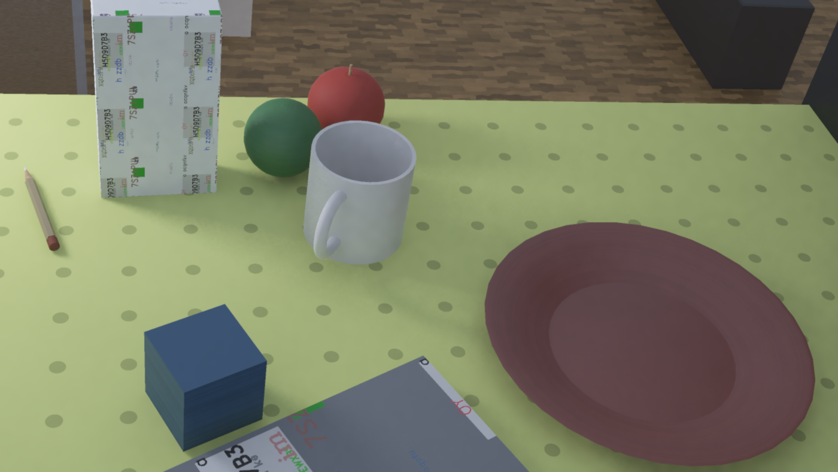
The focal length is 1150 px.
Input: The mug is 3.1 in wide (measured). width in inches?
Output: 3.1 in
